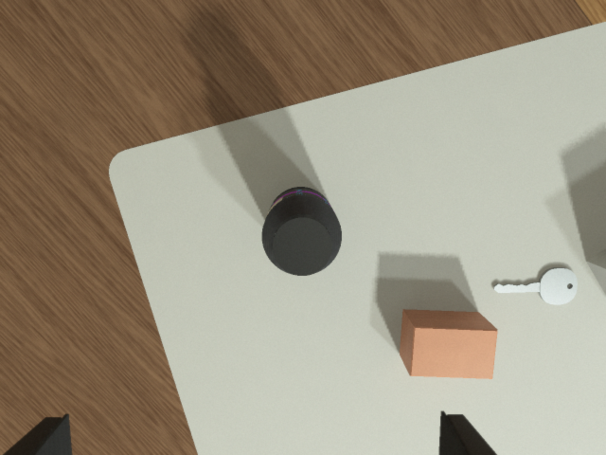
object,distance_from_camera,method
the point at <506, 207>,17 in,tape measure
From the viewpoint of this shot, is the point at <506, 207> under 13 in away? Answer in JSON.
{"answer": false}

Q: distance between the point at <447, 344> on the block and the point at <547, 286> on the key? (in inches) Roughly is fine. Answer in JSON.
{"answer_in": 4}

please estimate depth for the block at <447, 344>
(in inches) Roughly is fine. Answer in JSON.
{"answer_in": 16}

